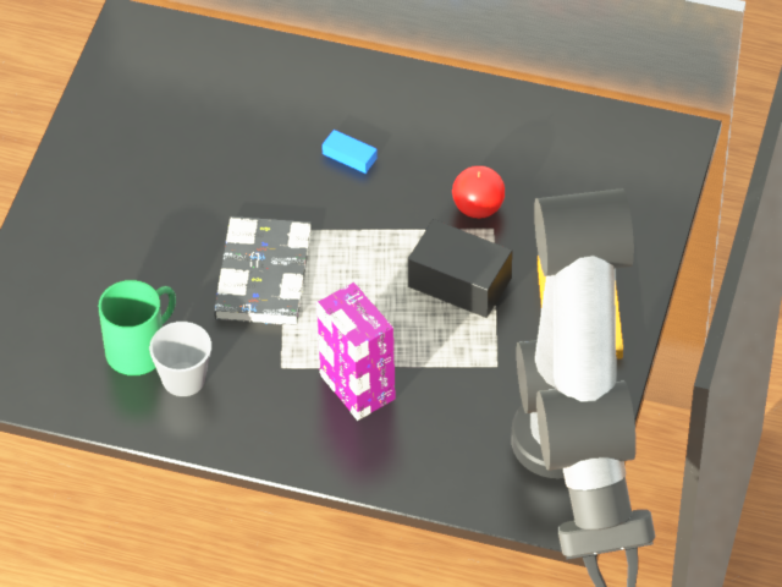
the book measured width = 0.12m.
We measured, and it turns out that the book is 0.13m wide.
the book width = 0.13m.
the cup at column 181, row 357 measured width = 0.08m.
